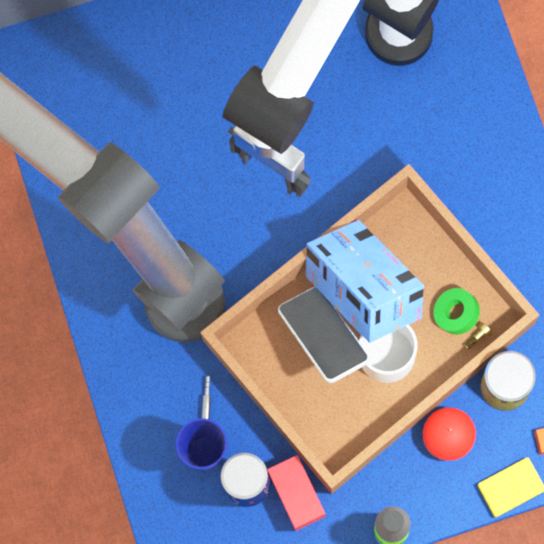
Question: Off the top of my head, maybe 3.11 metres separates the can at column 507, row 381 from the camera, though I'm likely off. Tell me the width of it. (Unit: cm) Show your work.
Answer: Depth ≈ 320.7 cm
Opposite edges: (485, 370), (529, 392)
Size in pixels = sqrt((529 - 485)^2 + (392 - 370)^2) = 49 px
Focal length ≈ 2200 px
Actual size = depth * size in pixels / focal length = 320.7 * 49 / 2200 = 7.1 cm
